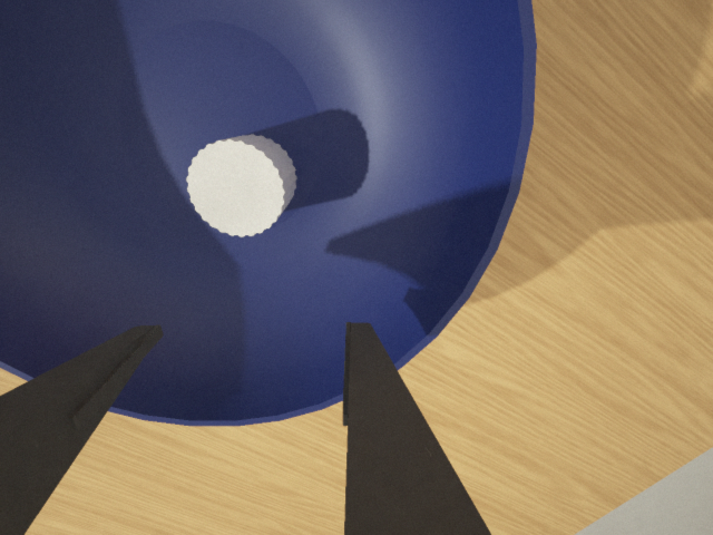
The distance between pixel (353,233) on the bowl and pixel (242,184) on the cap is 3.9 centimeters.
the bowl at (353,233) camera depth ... 11.5 centimeters.
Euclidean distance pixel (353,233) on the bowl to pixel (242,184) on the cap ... 3.9 centimeters.
